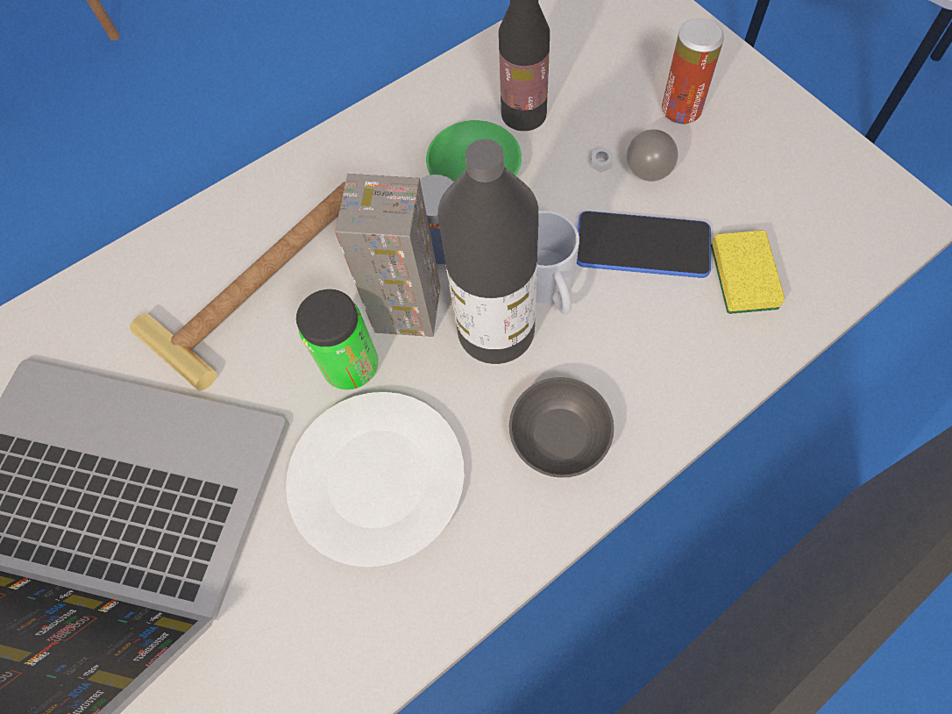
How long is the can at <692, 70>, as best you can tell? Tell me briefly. The span of the can at <692, 70> along its longest direction is 13 cm.
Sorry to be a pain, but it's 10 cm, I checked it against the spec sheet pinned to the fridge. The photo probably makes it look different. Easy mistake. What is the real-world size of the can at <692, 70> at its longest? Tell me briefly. Along its longest axis, the can at <692, 70> measures 10 cm.
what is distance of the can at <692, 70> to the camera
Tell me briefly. The range from the camera to the can at <692, 70> is 69 cm.
